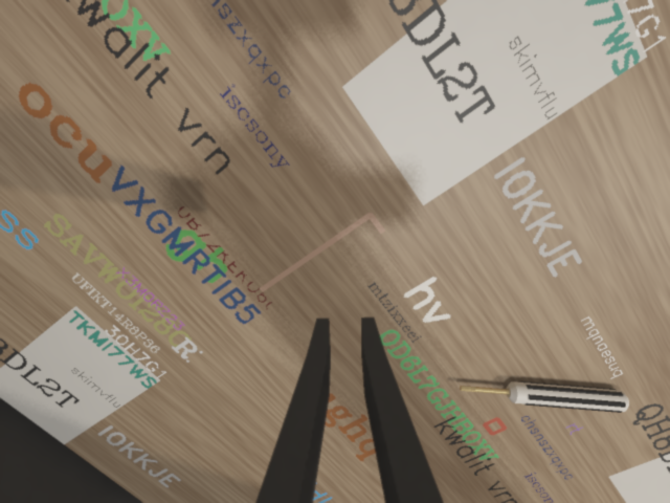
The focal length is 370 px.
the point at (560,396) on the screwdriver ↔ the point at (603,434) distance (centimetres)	7
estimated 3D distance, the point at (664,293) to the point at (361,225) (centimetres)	19
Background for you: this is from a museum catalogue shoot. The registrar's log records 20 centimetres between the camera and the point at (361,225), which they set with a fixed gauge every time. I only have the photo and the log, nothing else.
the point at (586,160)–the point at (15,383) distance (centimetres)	38
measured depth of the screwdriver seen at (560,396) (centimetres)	22
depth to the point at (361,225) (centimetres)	20
